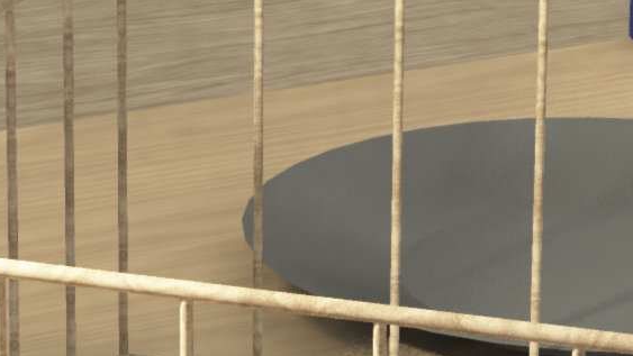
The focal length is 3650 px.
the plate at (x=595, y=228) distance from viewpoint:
53.8 in
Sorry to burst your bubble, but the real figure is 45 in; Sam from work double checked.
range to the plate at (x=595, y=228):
45 in
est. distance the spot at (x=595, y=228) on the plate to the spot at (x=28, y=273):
17.3 in
